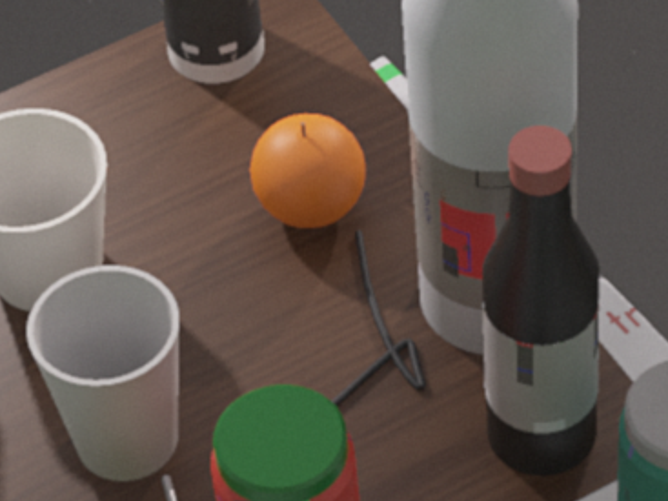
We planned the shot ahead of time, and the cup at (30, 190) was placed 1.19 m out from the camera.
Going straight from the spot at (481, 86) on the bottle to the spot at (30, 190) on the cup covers 0.25 m.
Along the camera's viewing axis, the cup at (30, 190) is 1.19 m out.
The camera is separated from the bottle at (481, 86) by 1.03 m.
